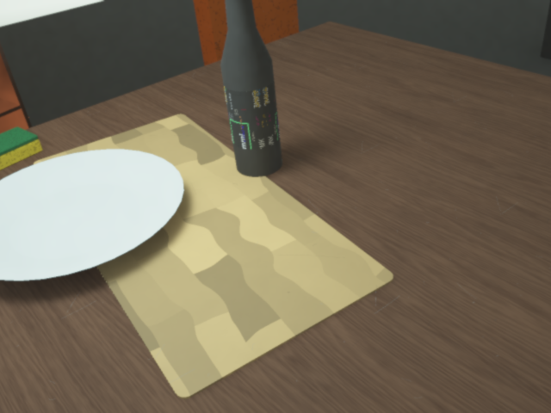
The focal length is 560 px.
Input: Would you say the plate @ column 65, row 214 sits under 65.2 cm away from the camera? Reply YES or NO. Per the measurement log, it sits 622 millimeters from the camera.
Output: YES
